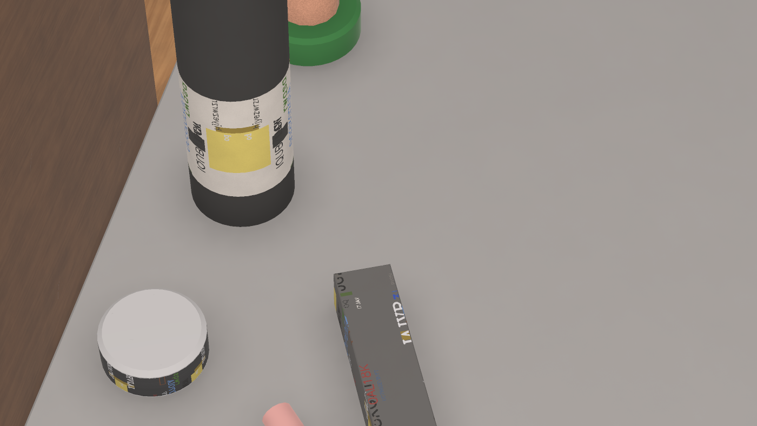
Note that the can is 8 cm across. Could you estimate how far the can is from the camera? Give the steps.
Actual size ≈ 8.0 cm (given)
Edge pixels: (99, 348), (207, 336)
Apparent size = √((207 − 99)² + (348 − 336)²) = 109 px
Focal length ≈ 1810 px
Depth = focal length × actual size / apparent size = 1810 × 8.0 / 109 = 132.8 cm
